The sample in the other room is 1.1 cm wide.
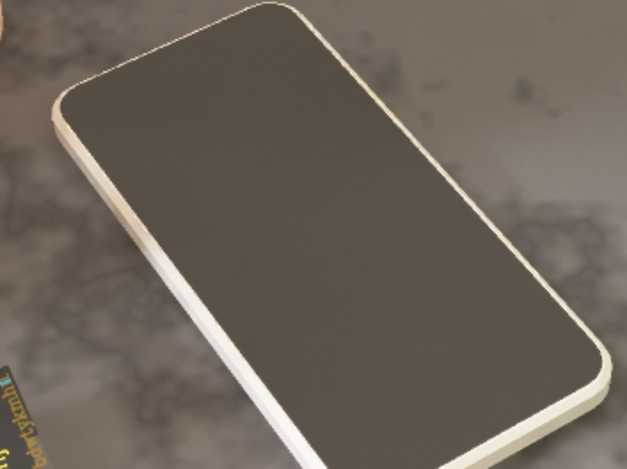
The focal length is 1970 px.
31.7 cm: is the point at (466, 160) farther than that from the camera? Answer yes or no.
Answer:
Yes
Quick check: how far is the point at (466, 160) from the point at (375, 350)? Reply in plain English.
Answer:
Straight-line distance, the point at (466, 160) to the point at (375, 350): 6.6 cm.
